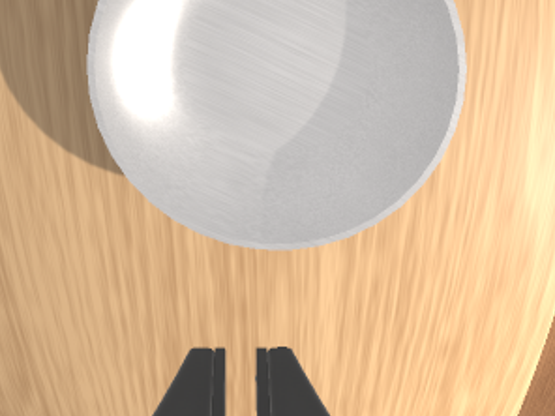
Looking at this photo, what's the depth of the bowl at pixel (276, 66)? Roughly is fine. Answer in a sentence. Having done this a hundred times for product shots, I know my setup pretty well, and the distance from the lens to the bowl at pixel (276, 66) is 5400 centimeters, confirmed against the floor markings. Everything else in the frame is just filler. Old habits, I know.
It looks closer to 22 centimeters, so I'd double-check that 5400 centimeters.
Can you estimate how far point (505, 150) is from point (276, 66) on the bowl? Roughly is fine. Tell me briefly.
About 11 centimeters.
